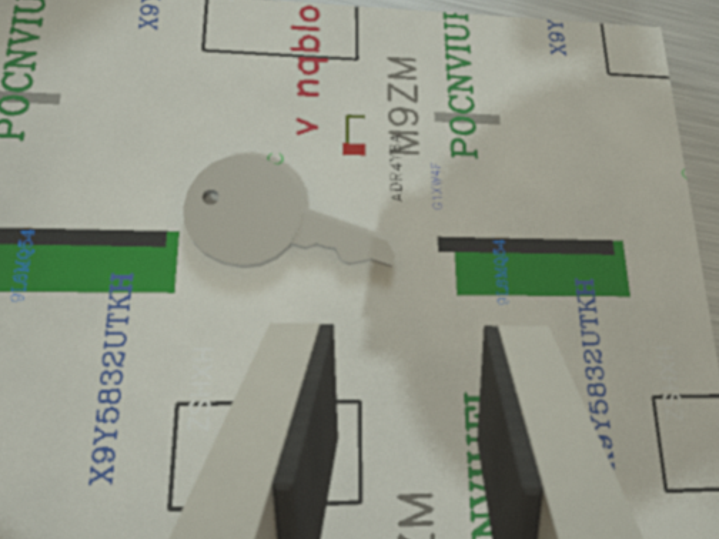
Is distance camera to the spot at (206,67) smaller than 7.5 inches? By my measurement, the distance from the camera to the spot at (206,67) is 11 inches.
No.
